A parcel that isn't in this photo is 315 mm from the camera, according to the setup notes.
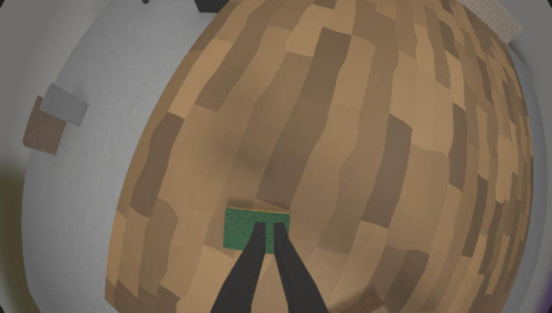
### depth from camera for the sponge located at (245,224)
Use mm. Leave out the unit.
239

